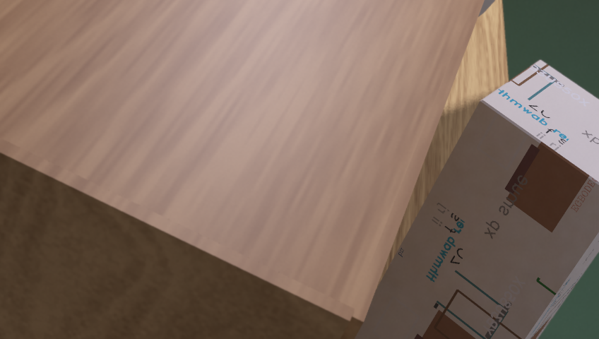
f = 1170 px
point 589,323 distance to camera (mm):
1961
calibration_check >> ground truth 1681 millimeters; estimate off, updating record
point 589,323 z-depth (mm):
1681
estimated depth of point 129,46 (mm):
311
